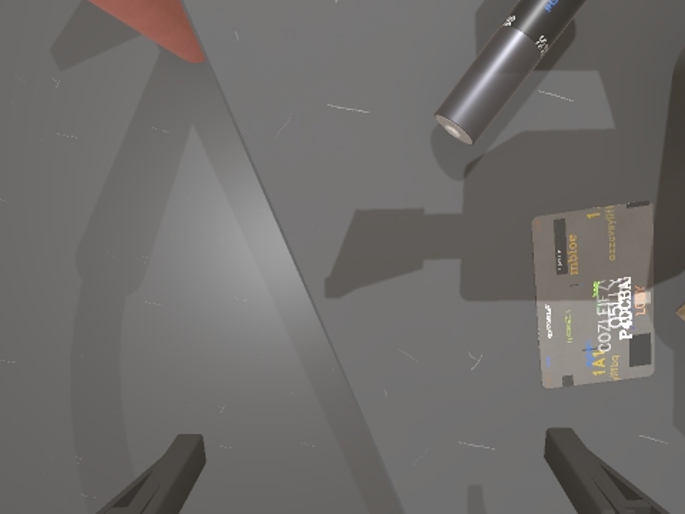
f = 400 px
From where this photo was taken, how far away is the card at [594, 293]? 182 millimetres
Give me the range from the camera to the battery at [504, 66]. 147 millimetres
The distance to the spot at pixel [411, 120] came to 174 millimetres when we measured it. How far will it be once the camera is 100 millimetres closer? 74 millimetres
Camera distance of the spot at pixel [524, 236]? 180 millimetres
